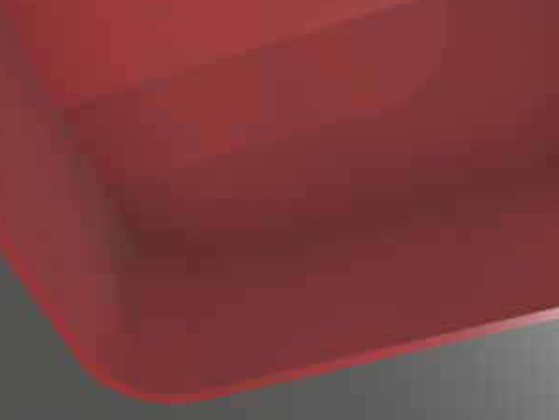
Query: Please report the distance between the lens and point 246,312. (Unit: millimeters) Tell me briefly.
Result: Looks like 325 mm.
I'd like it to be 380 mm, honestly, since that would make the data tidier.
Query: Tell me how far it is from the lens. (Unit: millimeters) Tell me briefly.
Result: About 325 mm from the camera.
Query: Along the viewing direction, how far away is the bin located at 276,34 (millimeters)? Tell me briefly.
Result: Roughly 300 mm.
